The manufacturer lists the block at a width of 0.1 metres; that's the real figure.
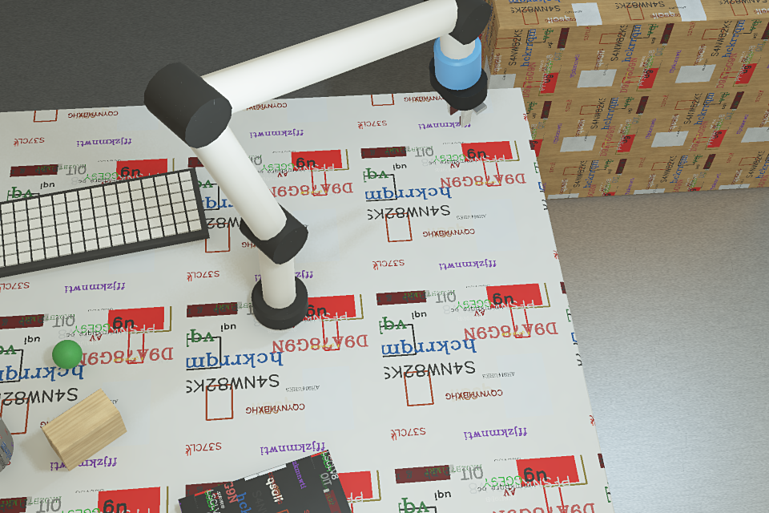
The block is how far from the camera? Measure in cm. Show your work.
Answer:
Physical size = 10.0 cm (as stated)
Opposite edges: (54, 450), (116, 408)
Apparent size = sqrt((116 - 54)**2 + (450 - 408)**2) = 75 px
Focal length ~ 1080 px
Depth = focal length * physical size / apparent size = 1080 * 10.0 / 75 = 144.0 cm
